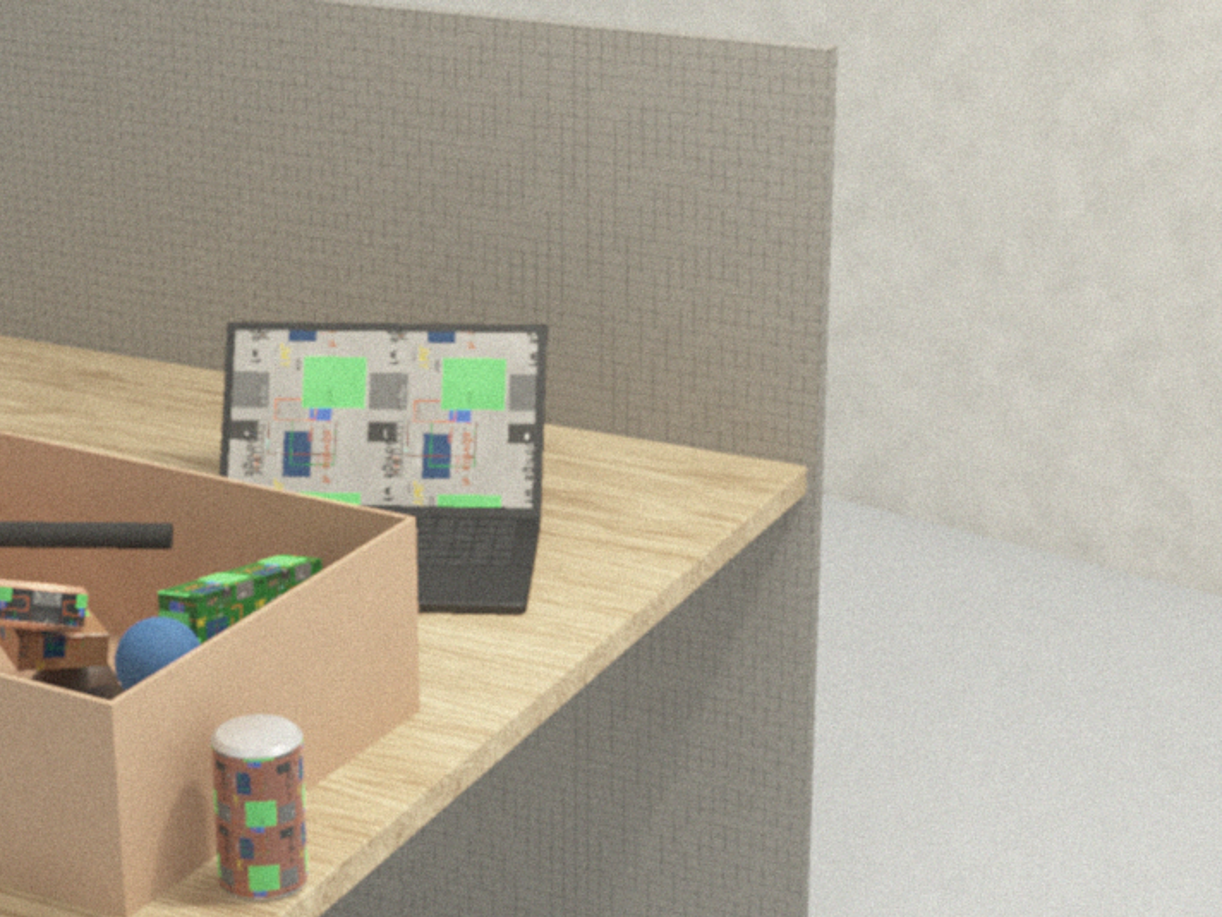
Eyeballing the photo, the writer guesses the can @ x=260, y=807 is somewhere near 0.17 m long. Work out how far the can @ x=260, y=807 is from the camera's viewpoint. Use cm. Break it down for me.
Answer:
Real size ≈ 13.4 cm
Opposite edges: (255, 715), (263, 900)
Size in the image = √((263 − 255)² + (900 − 715)²) = 185 px
Focal length ≈ 3040 px
Distance = focal length × real size ÷ size in the image = 3040 × 13.4 ÷ 185 = 220.2 cm
